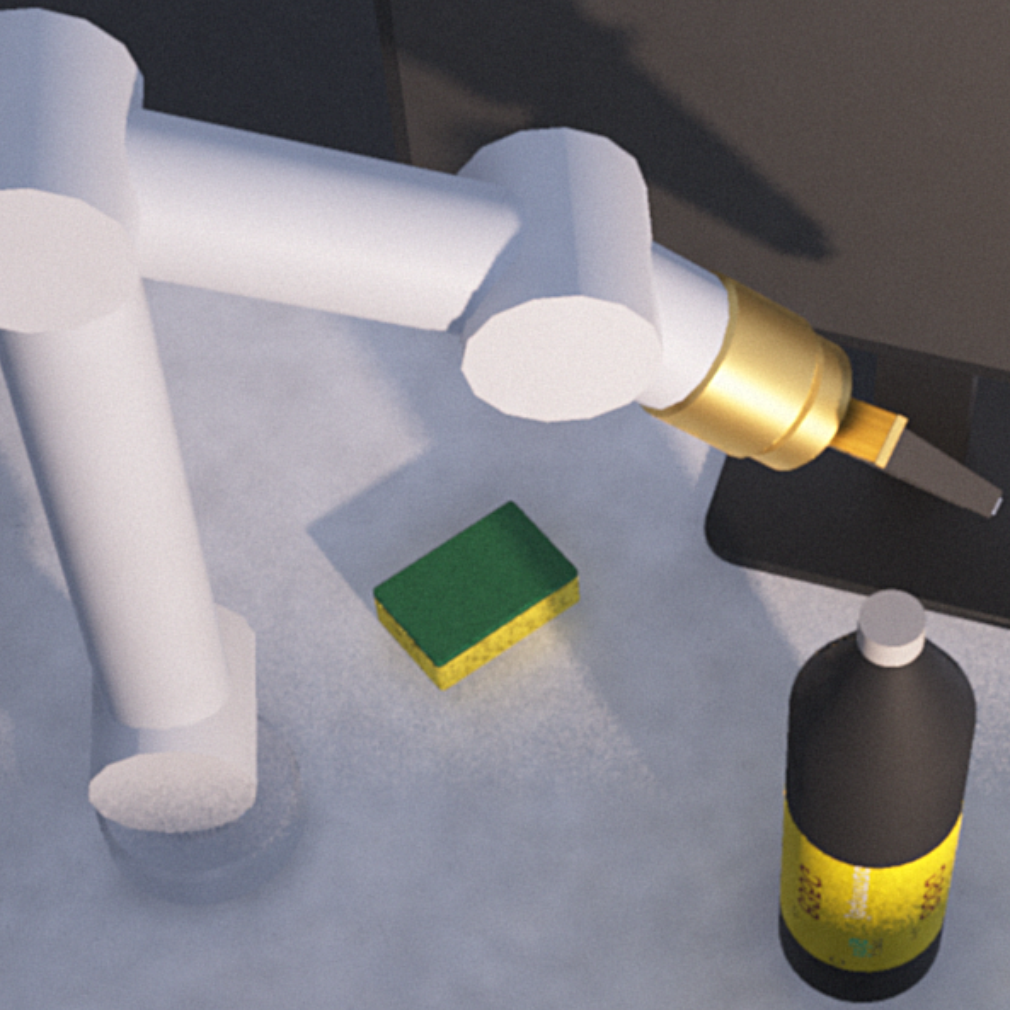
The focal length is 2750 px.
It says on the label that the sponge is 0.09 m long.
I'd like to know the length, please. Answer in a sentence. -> It's 0.09 m long.
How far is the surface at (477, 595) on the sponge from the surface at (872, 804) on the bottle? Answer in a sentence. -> It comes to 0.31 m.
